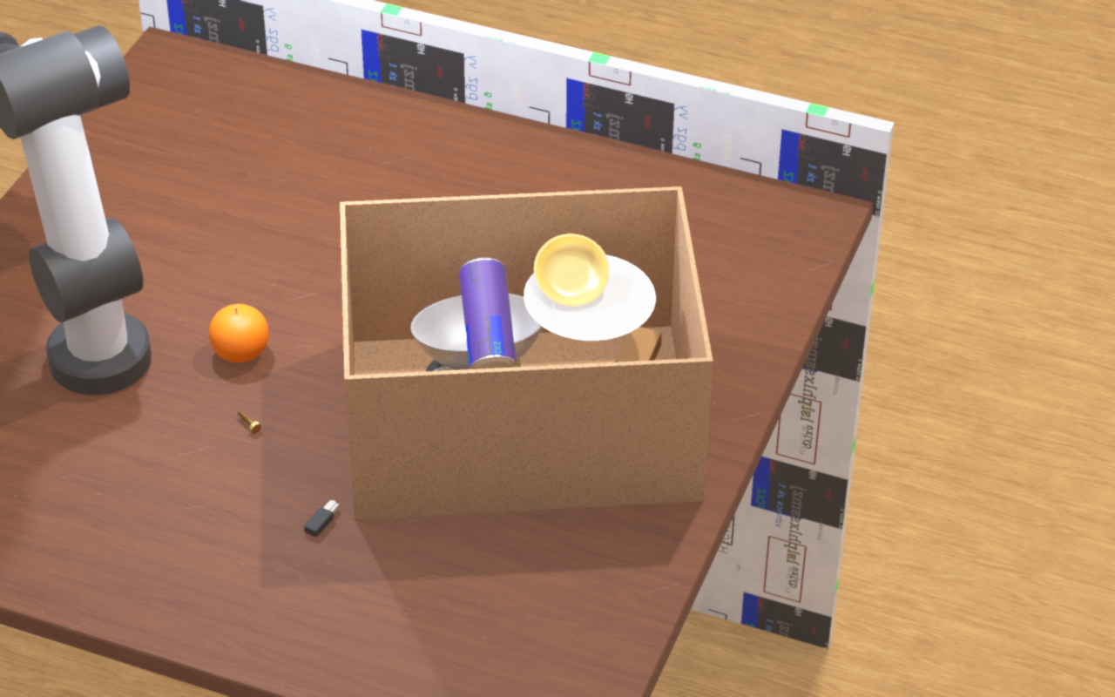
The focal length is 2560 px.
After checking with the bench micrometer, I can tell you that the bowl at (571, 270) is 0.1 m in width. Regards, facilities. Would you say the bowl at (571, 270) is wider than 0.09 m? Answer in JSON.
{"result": true}

